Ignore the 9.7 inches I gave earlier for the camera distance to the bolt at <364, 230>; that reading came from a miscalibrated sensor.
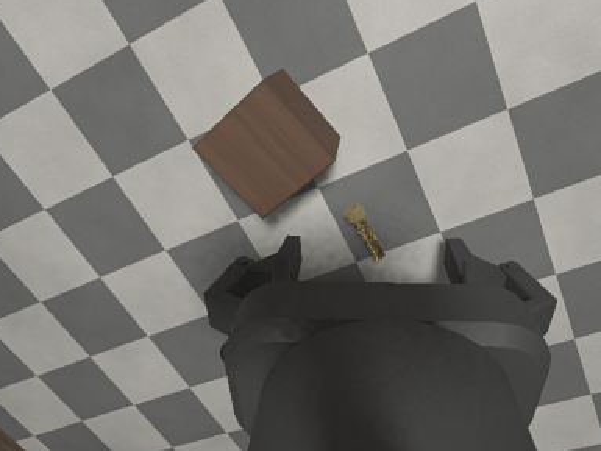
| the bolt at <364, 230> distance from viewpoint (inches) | 7.5 |
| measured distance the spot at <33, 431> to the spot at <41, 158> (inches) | 8.3 |
